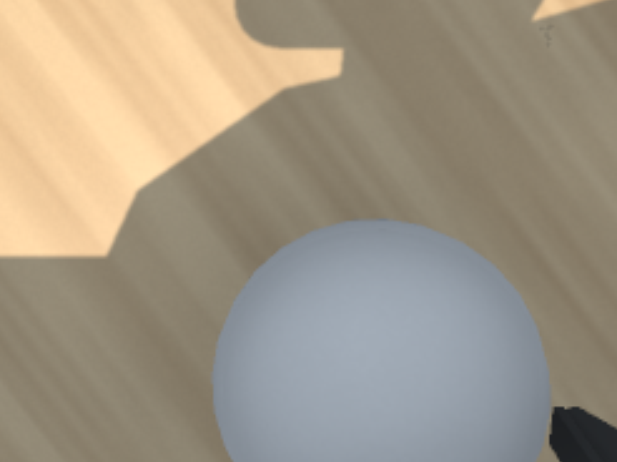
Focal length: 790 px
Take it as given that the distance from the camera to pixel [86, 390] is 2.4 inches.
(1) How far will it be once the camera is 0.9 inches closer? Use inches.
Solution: 1.5 inches
